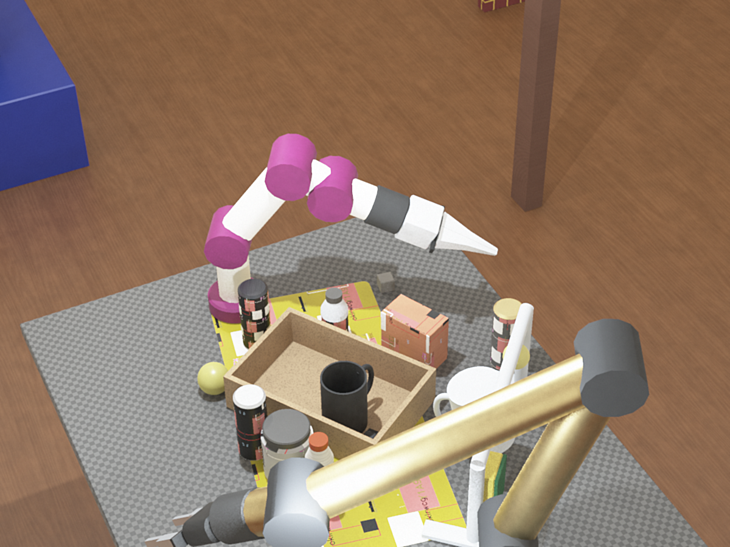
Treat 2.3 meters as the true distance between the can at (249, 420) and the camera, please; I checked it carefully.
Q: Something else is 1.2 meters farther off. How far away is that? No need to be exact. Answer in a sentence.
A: It works out to 3.5 meters.
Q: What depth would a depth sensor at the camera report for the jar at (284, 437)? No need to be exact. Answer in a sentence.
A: The jar at (284, 437) has a depth from the camera of 2.3 meters.
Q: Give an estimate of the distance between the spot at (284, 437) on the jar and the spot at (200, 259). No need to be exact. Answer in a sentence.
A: The distance from the spot at (284, 437) on the jar to the spot at (200, 259) is 1.6 meters.
